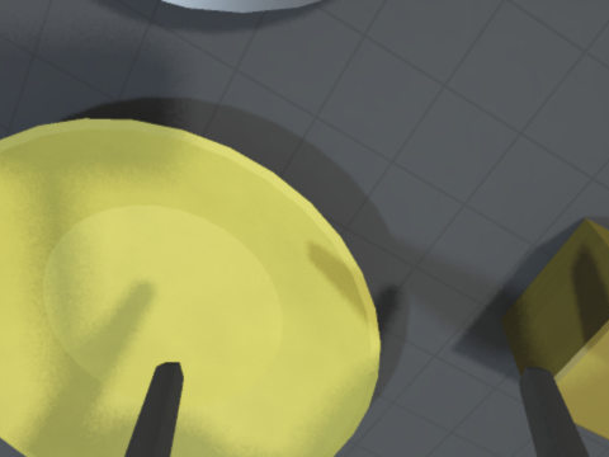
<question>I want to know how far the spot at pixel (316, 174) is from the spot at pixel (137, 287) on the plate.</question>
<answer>The 3D distance between the spot at pixel (137, 287) on the plate and the spot at pixel (316, 174) comes to 3.2 in.</answer>
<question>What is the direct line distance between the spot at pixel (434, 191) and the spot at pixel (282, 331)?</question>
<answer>The spot at pixel (434, 191) and the spot at pixel (282, 331) are 3.1 in apart.</answer>
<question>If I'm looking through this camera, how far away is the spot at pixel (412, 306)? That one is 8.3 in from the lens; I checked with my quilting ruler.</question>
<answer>The camera is separated from the spot at pixel (412, 306) by 8.3 in.</answer>
